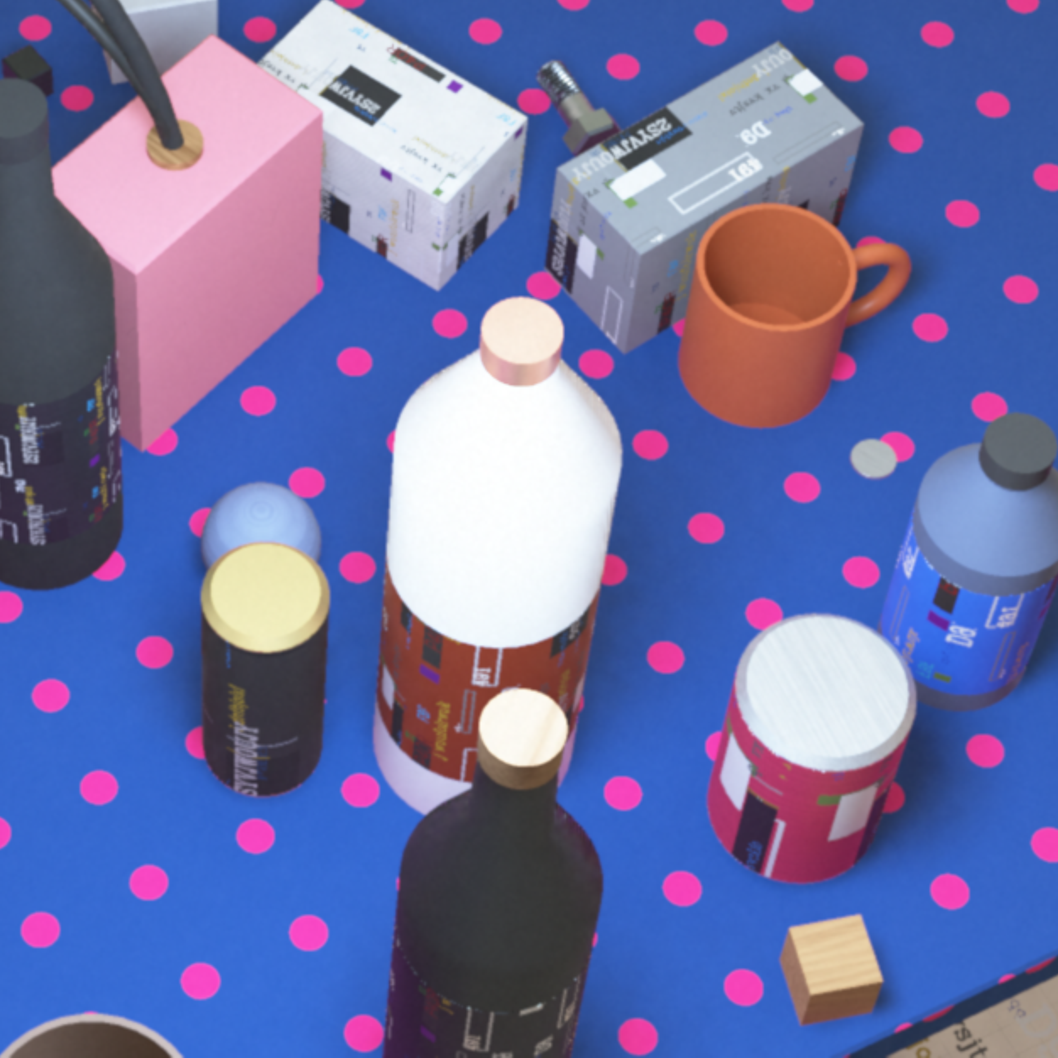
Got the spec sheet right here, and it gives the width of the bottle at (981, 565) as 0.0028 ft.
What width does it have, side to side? Roughly 0.2 ft. The 0.0028 ft figure must have the wrong number or unit.
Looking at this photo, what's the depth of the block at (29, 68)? 5.7 ft
